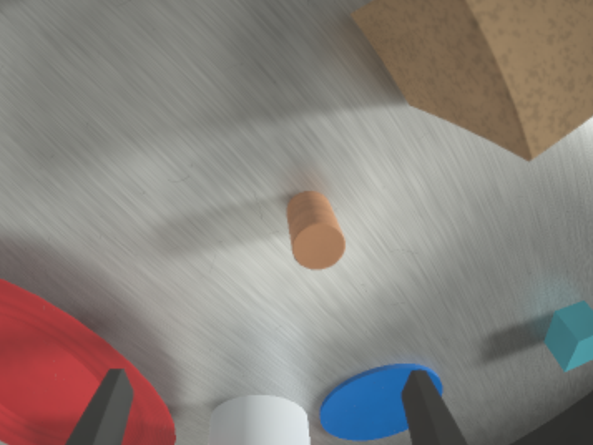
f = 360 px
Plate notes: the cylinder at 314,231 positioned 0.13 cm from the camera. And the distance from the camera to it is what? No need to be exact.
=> 0.13 cm can't be right. It looks like about 0.13 metres.
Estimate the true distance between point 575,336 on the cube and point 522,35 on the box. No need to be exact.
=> They're about 0.23 metres apart.
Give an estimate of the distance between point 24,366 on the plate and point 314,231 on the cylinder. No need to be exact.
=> ~0.24 metres
